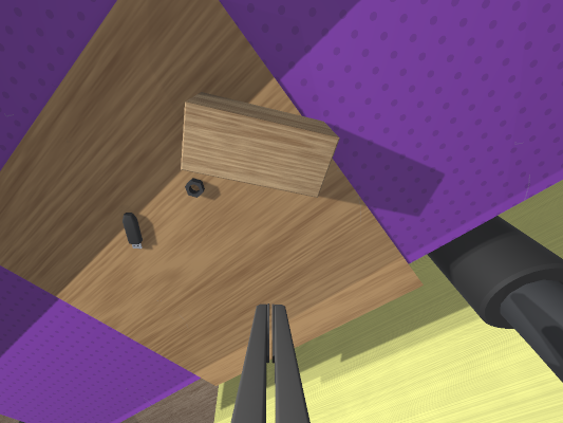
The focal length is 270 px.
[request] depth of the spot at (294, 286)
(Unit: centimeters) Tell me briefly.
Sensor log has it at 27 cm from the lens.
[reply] The spot at (294, 286) is at a depth of 27 cm.
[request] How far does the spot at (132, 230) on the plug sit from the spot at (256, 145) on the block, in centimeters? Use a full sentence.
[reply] Taking depth into account, the spot at (256, 145) on the block and the spot at (132, 230) on the plug are 14 cm apart.
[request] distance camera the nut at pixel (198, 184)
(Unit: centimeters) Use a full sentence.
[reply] The range from the camera to the nut at pixel (198, 184) is 20.3 cm.
